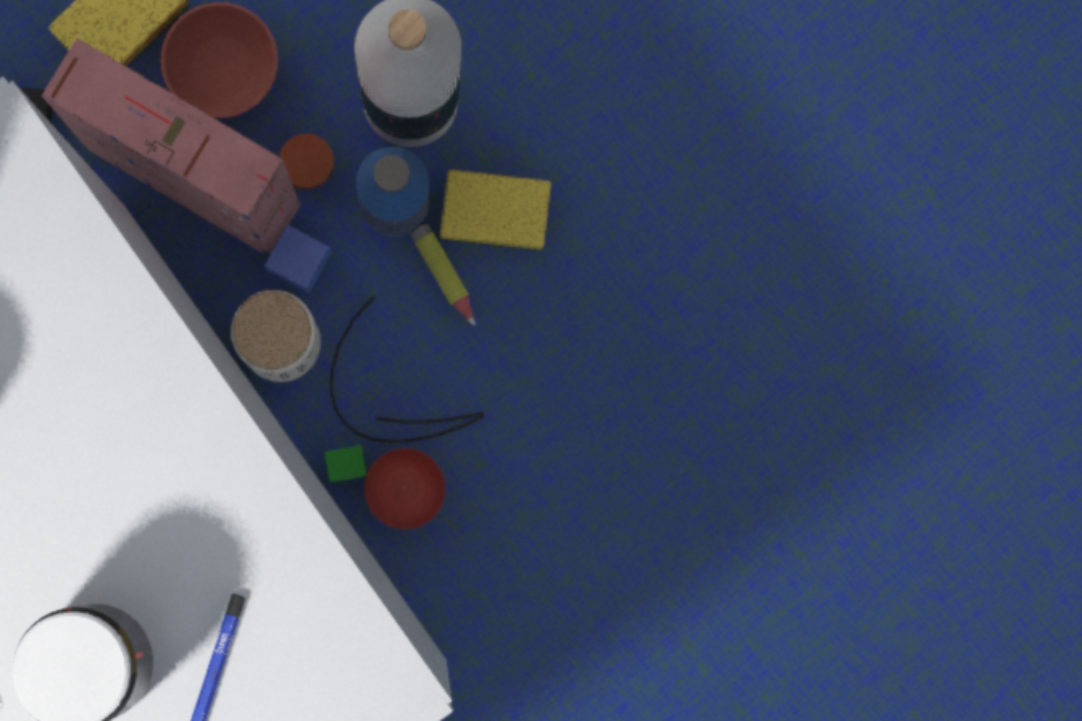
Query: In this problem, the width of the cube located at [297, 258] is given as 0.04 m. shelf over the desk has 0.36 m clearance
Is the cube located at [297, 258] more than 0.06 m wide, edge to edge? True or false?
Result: false
